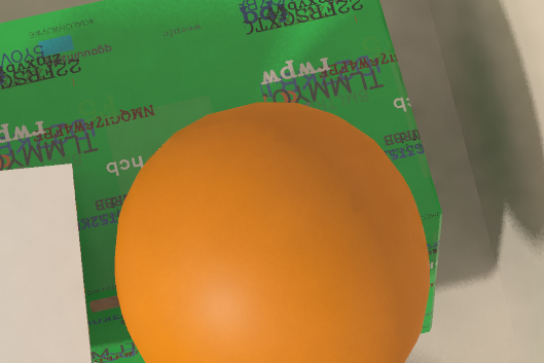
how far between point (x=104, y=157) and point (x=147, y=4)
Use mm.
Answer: 41mm.
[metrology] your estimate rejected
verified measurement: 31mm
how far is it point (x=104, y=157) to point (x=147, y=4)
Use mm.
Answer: 31mm.
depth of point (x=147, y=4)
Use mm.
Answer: 475mm.
